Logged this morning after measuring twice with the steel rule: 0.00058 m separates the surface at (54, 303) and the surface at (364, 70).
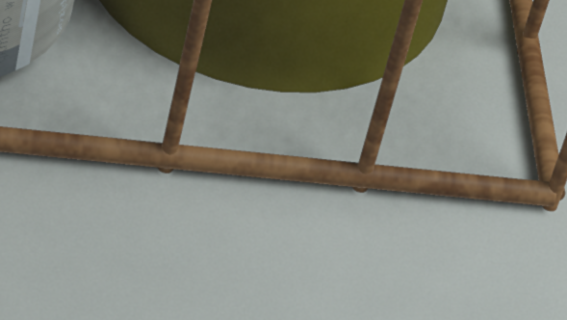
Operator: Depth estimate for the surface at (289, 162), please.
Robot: ~0.685 m
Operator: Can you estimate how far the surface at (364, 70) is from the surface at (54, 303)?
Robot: 0.00058 m can't be right. It looks like about 0.114 m.
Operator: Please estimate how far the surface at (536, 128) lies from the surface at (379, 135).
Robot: ~0.052 m
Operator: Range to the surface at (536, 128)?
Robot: ~0.712 m
